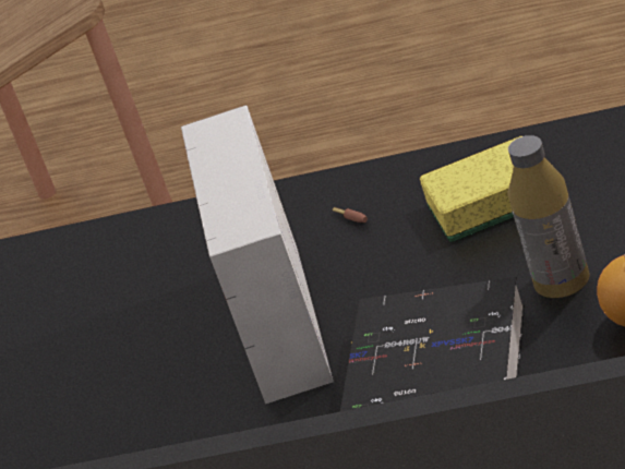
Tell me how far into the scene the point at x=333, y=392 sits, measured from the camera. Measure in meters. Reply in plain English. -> The point at x=333, y=392 sits about 2.22 m away.
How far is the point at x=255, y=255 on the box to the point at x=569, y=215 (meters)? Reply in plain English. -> Approximately 0.28 m.
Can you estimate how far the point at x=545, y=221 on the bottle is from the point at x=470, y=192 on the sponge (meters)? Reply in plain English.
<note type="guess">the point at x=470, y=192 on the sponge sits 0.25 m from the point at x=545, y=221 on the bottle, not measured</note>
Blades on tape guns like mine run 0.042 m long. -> About 0.16 m.
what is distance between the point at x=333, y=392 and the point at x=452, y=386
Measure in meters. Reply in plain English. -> Approximately 0.14 m.
